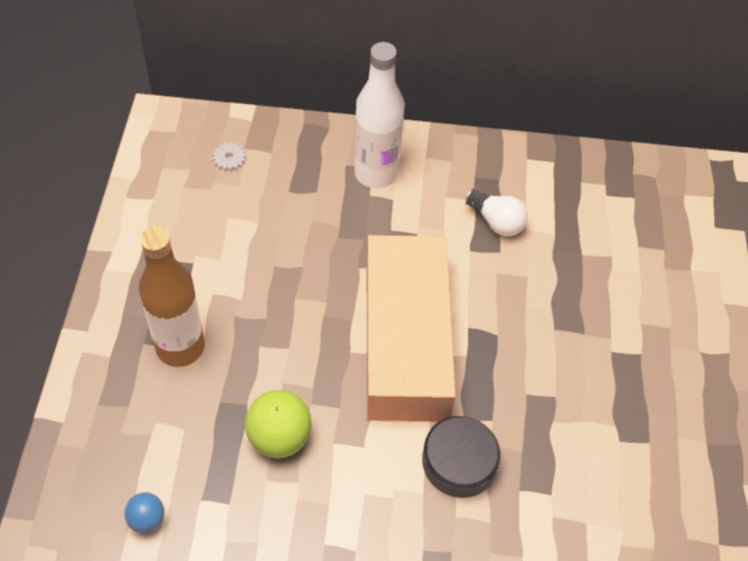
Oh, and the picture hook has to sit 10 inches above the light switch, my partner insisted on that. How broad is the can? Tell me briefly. Something like 3.2 inches.
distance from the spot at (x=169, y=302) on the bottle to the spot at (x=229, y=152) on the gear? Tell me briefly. My estimate is 13.6 inches.
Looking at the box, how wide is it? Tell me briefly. The box: about 3.8 inches.
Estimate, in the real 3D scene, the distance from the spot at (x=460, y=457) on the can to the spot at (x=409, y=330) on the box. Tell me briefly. ~6 inches
